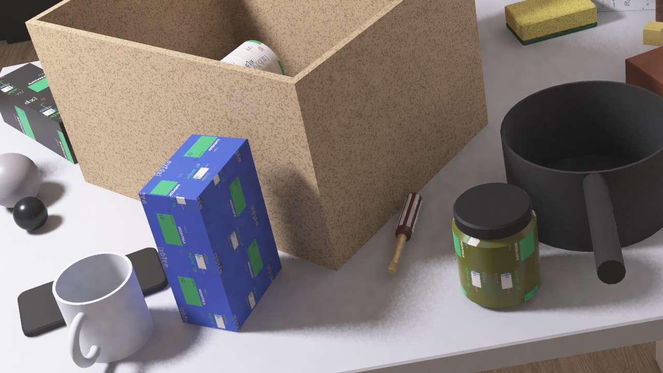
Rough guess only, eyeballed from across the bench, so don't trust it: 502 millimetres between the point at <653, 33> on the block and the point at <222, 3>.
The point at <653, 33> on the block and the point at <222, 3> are 560 millimetres apart.
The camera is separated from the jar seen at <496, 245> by 924 millimetres.
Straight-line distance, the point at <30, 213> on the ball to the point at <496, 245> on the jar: 565 millimetres.
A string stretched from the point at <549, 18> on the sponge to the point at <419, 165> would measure 354 millimetres.
